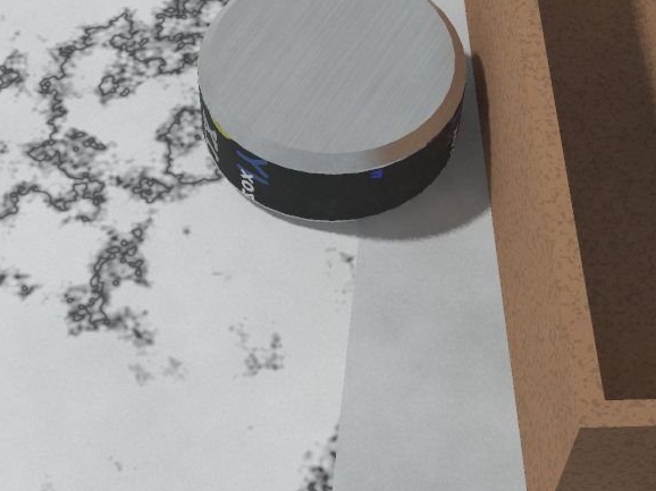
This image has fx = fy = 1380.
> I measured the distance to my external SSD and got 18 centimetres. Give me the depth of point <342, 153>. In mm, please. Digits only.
412
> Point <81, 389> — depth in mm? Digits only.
407
